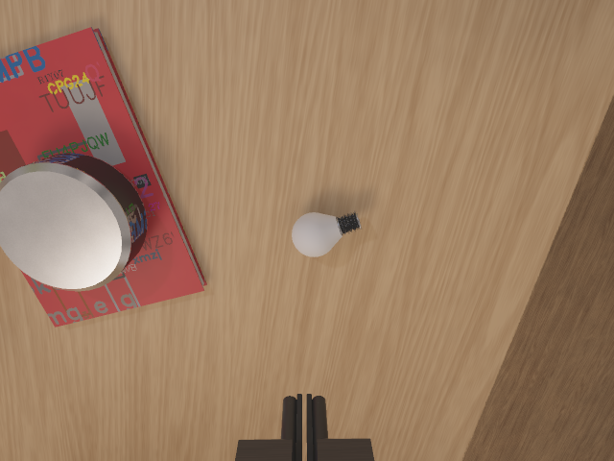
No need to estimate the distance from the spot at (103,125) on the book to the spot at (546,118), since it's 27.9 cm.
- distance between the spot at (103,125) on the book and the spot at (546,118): 27.9 cm
